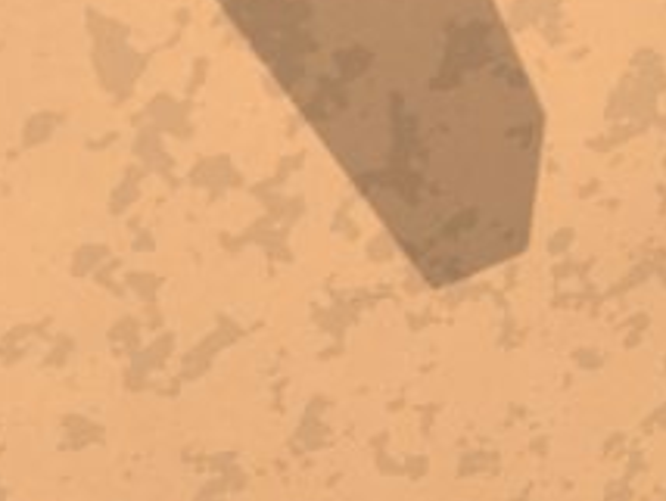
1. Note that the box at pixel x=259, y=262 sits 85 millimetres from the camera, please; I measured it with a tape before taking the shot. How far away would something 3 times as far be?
255 millimetres
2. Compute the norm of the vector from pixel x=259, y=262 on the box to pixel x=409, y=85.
Around 16 millimetres
